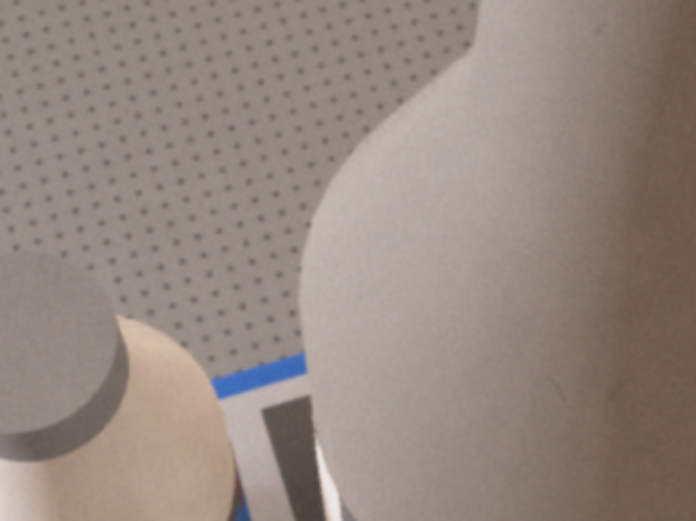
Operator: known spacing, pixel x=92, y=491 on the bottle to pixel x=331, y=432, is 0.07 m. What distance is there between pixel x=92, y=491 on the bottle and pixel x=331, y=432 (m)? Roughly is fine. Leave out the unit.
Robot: 0.07
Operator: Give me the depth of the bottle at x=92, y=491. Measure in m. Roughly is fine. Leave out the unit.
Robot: 0.36
